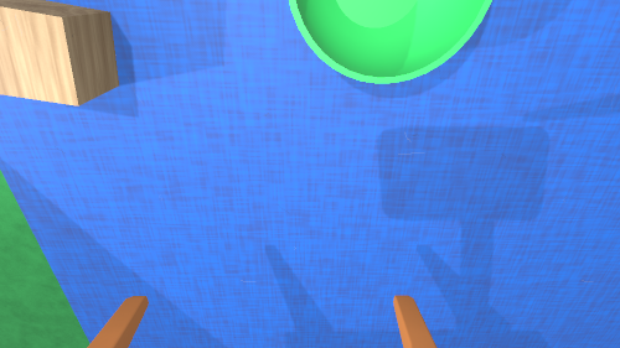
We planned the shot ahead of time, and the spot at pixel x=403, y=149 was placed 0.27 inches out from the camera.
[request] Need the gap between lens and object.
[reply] 0.27 inches can't be right. It looks like about 8.5 inches.
